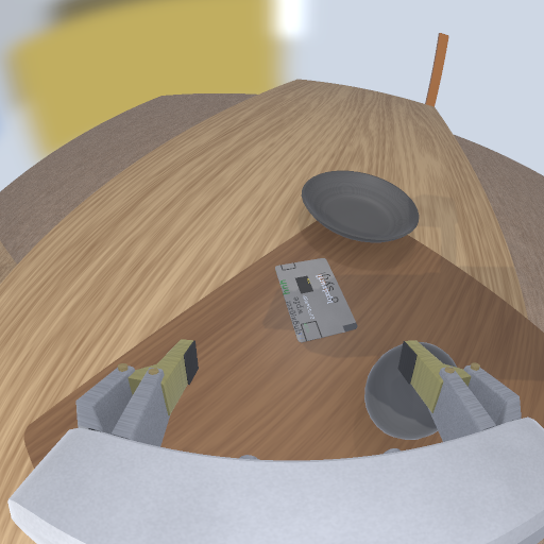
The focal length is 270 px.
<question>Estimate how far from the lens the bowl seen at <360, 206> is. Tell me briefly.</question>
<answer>Somewhere near 0.334 m.</answer>
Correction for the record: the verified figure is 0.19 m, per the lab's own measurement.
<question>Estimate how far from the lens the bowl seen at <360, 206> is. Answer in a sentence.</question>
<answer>It's 0.19 m.</answer>
